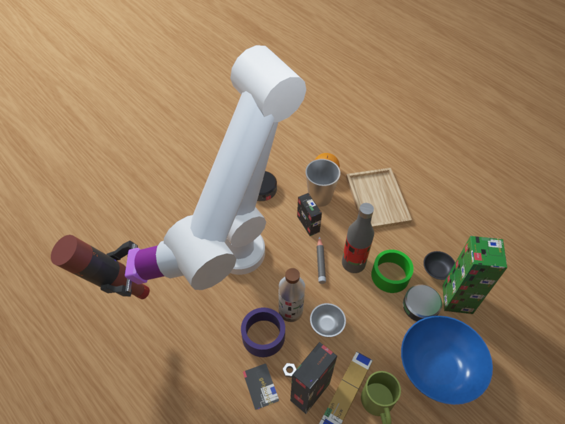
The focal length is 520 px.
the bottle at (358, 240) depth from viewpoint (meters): 1.149
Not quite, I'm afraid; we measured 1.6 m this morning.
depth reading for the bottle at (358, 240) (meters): 1.6
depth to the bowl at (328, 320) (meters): 1.655
